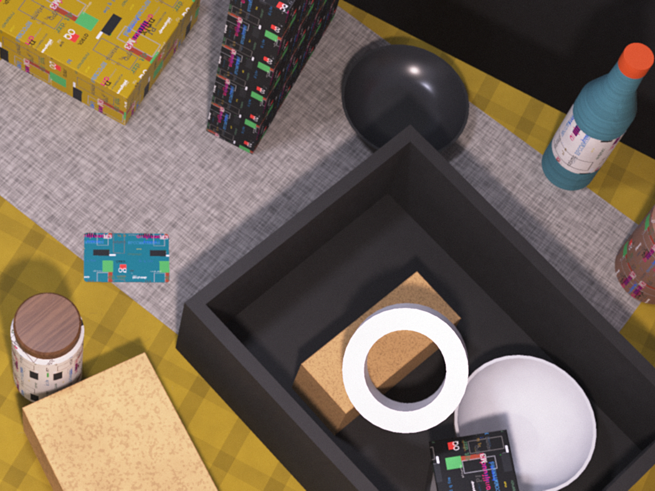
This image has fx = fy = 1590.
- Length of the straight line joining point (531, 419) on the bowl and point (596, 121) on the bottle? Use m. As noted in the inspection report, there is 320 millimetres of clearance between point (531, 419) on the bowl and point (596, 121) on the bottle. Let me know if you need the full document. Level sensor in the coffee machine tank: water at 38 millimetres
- 0.32m
